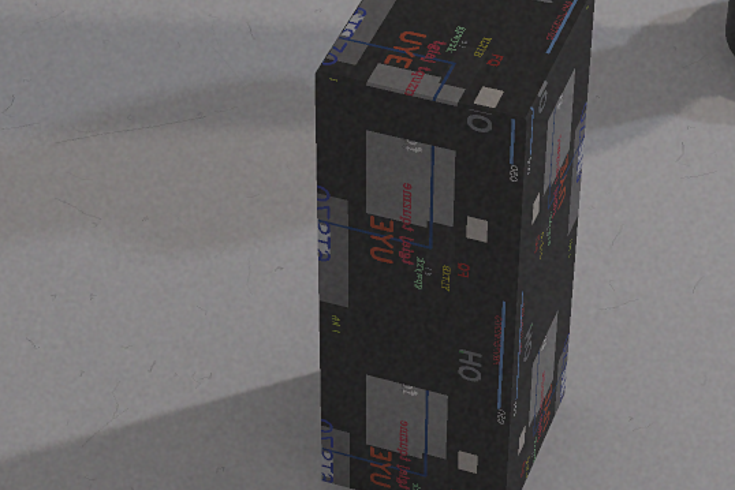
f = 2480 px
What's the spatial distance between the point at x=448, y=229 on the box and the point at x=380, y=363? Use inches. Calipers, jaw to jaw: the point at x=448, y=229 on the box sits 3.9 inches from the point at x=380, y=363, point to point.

3.9 inches

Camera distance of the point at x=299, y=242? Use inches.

54.7 inches

